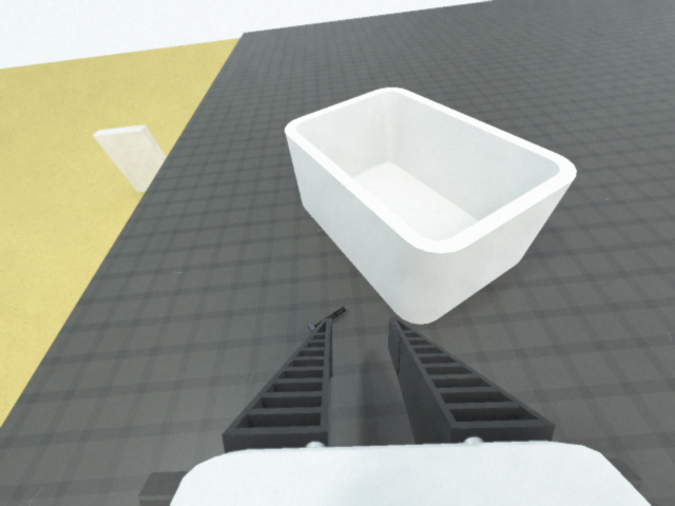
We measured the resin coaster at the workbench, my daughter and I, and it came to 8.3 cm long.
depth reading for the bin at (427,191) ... 26.5 cm
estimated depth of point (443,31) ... 60.4 cm
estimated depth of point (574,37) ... 50.6 cm
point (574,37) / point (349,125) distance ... 56.1 cm
